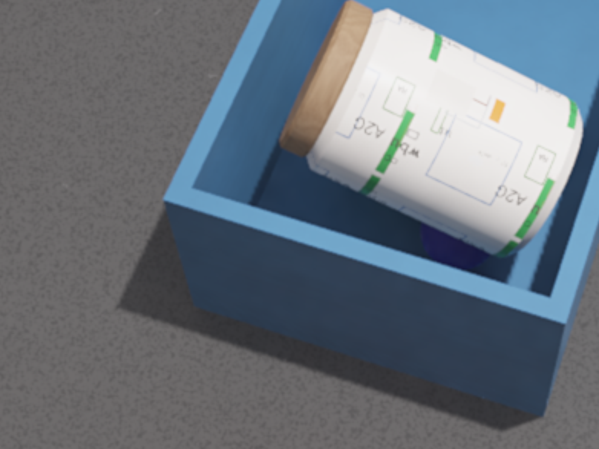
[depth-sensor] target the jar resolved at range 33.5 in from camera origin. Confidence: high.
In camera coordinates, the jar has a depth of 33.5 in.
